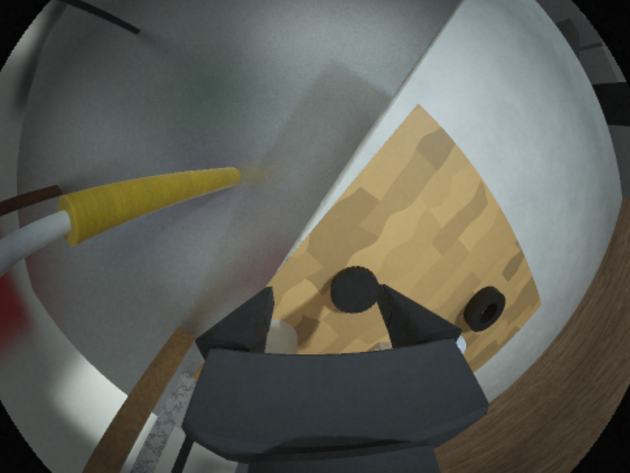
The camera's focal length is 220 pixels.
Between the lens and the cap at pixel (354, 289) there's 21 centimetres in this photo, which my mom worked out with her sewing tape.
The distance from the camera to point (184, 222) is 104 centimetres.
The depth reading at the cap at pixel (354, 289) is 21 centimetres.
